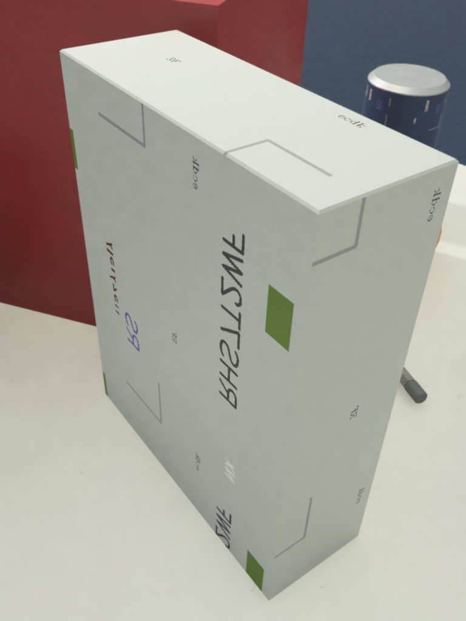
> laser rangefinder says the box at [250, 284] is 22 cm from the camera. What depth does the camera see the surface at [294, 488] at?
That's 26.2 cm.
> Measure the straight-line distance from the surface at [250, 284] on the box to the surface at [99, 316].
Straight line: 17.1 cm.
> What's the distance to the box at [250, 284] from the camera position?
22 cm from the camera.
